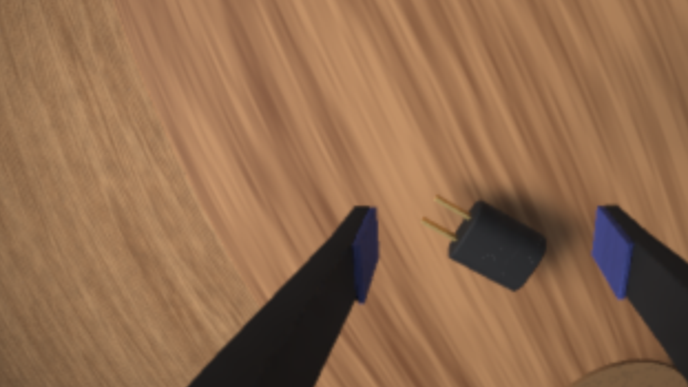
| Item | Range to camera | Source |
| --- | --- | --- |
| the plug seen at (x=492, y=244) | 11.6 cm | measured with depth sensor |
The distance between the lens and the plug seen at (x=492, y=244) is 11.6 cm.
